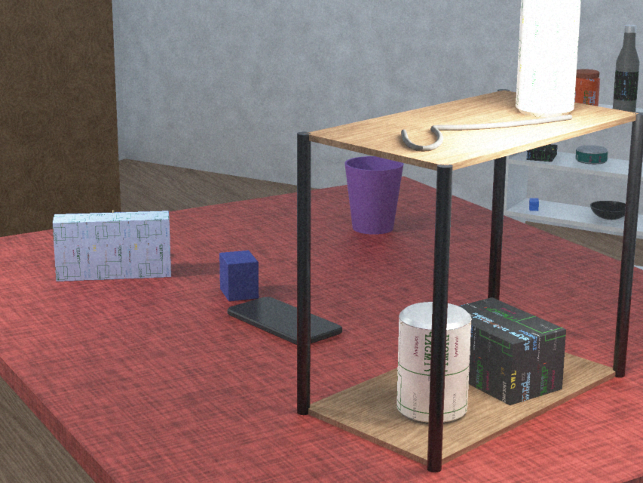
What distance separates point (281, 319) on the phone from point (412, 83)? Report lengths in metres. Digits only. 3.66
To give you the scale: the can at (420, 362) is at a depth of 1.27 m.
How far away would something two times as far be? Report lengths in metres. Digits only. 2.54
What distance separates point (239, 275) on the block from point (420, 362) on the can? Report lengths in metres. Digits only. 0.42
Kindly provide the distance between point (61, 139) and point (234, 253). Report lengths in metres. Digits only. 2.97
